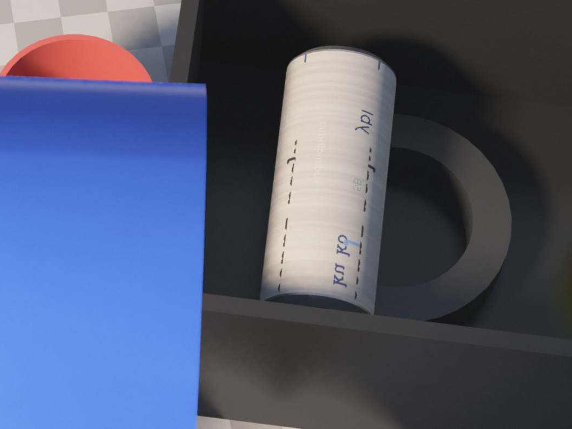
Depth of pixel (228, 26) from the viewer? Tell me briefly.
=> The distance between the lens and pixel (228, 26) is 1188 millimeters.
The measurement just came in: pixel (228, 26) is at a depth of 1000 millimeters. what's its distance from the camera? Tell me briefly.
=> Seen from the camera, pixel (228, 26) lies at a depth of 1000 millimeters.
